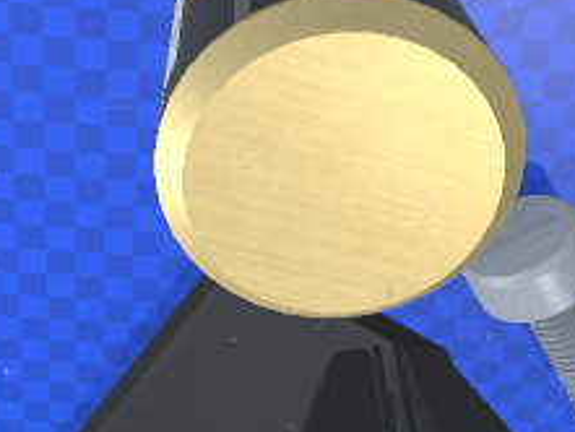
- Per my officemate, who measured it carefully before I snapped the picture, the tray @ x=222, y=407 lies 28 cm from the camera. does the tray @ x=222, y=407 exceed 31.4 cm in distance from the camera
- no
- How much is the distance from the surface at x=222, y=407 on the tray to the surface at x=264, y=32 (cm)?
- about 19.3 cm
